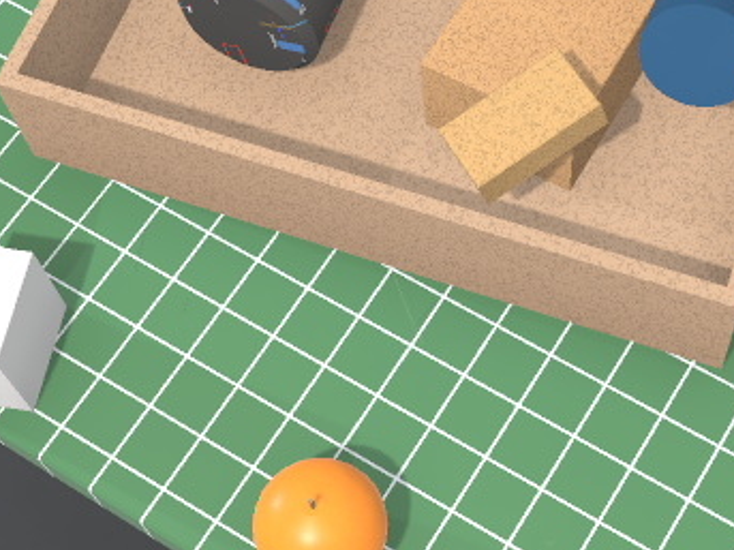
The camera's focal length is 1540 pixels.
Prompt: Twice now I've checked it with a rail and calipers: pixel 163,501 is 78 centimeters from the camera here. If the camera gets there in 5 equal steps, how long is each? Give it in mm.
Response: 156 mm

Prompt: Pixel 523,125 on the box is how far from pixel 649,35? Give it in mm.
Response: 75 mm

